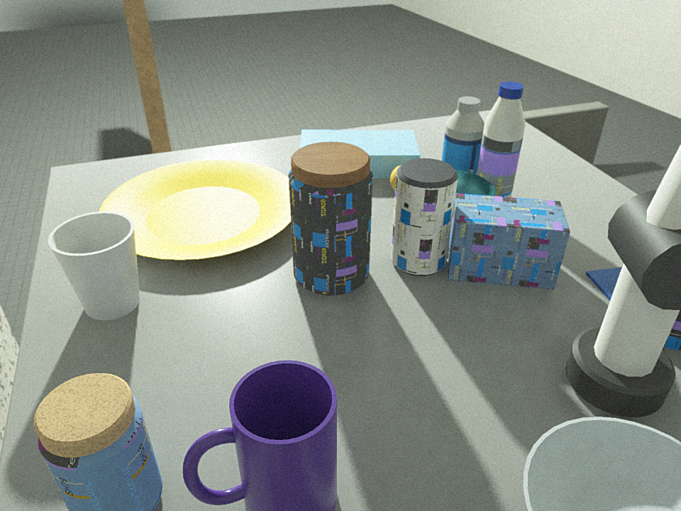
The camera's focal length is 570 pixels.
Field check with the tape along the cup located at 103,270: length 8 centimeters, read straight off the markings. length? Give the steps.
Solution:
Physical size = 8.0 cm (given)
Answer: 8.0 cm
